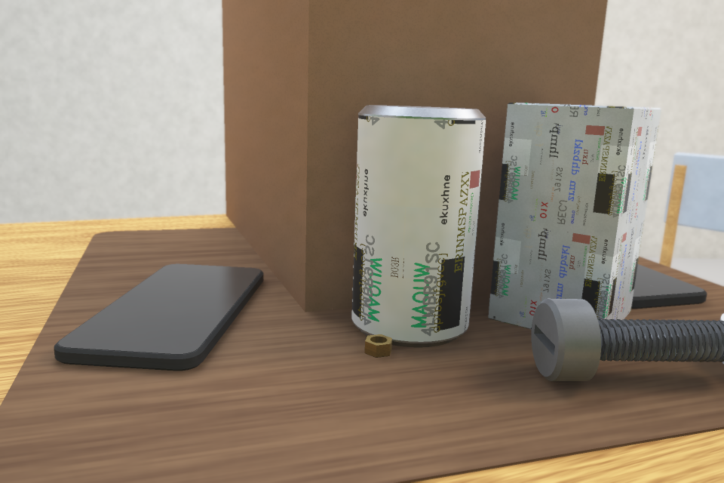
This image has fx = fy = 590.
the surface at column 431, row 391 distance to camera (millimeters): 262
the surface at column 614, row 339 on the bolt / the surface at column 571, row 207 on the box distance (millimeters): 76
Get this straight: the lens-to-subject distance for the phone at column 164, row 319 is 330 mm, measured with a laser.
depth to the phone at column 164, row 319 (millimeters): 330
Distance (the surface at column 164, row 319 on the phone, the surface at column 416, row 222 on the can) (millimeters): 151
